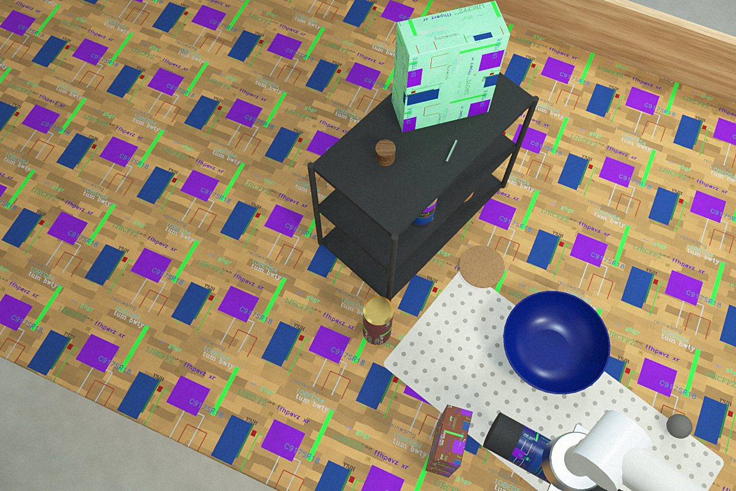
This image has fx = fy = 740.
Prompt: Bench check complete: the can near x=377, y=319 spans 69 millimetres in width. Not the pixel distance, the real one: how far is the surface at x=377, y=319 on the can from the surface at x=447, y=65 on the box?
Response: about 613 millimetres

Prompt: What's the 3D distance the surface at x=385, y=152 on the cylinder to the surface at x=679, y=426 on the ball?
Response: about 967 millimetres

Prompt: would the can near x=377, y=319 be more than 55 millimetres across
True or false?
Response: true

